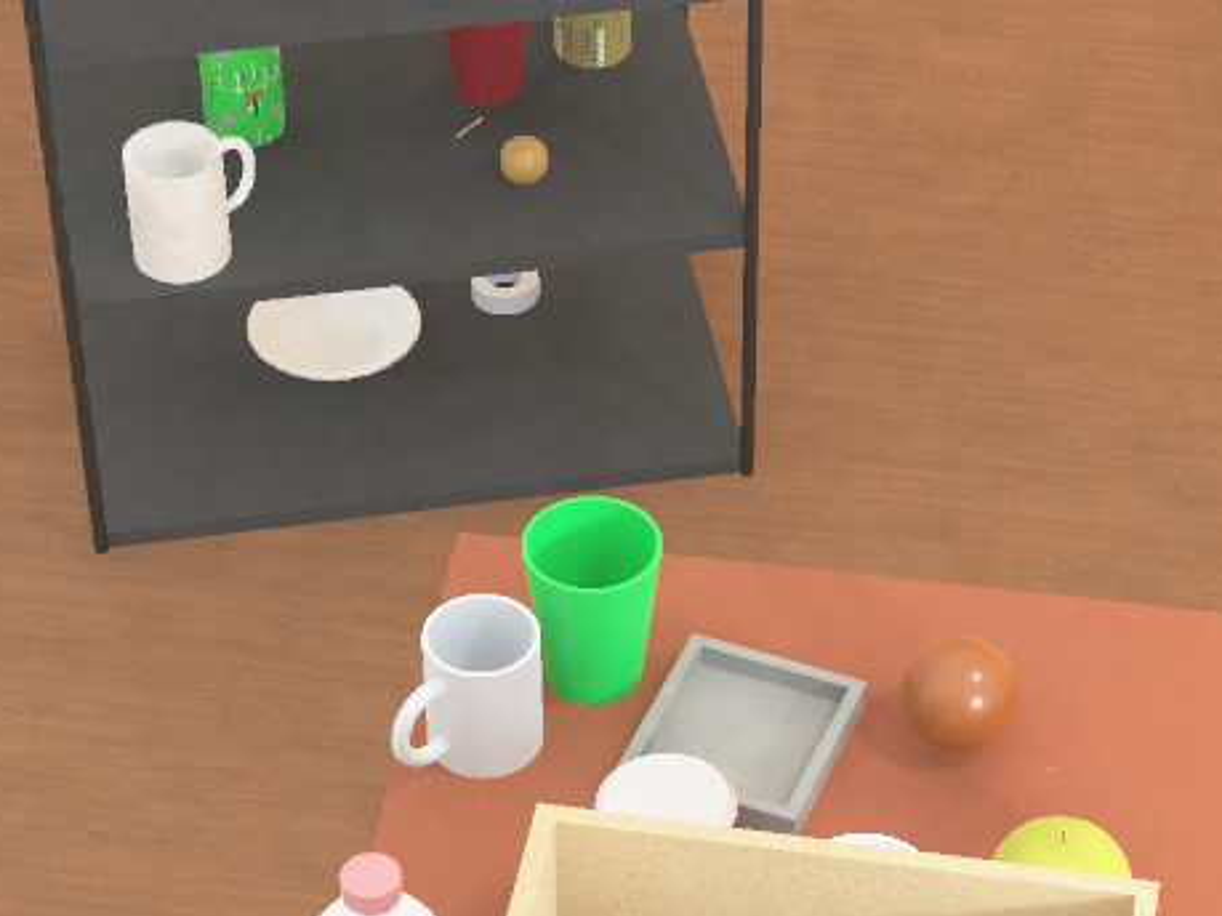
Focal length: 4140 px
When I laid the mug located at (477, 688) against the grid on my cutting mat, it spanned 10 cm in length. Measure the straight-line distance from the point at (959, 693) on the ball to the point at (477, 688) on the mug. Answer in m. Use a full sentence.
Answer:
The segment joining the point at (959, 693) on the ball and the point at (477, 688) on the mug has a length of 0.27 metres.
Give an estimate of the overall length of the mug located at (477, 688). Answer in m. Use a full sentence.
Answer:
The longest visible dimension of the mug located at (477, 688) is 0.1 metres.
